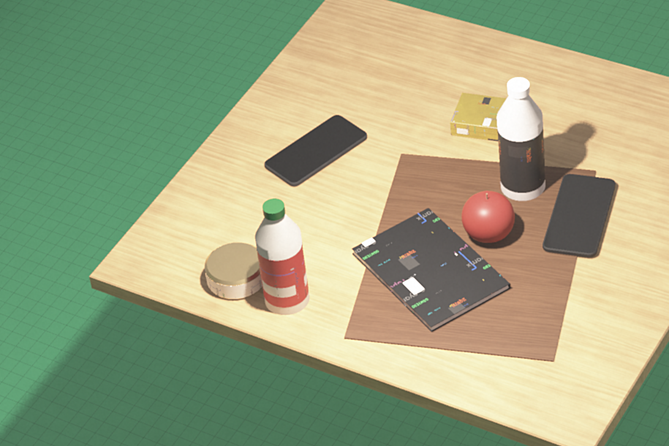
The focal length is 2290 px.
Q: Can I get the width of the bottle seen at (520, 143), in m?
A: 0.06 m.
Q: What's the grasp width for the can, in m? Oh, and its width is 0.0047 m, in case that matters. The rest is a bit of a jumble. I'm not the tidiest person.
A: About 0.07 m, going by the photo. Is 0.0047 m a typo?
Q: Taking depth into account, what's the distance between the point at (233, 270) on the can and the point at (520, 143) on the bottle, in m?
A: 0.43 m.
